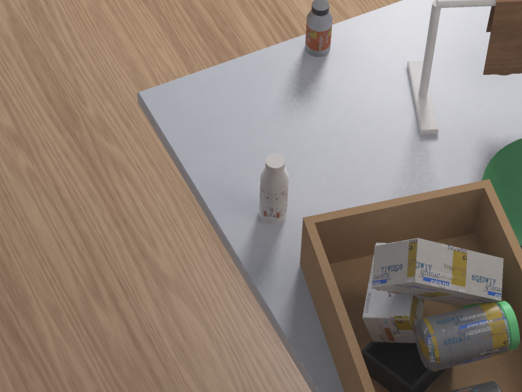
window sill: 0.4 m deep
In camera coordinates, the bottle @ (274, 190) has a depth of 2.3 m.
